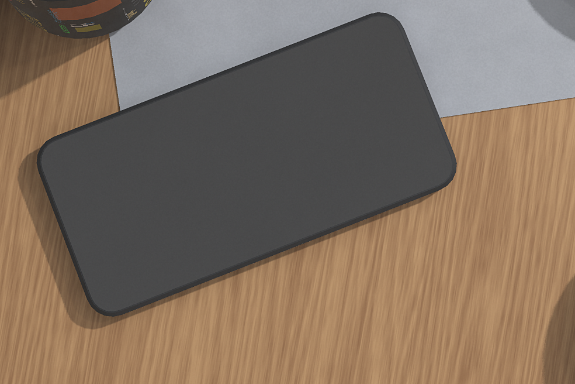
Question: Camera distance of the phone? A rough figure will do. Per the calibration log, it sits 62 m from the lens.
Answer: Roughly 62 cm. The 62 m figure must have the wrong number or unit.

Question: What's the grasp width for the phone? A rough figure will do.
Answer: ~7 cm

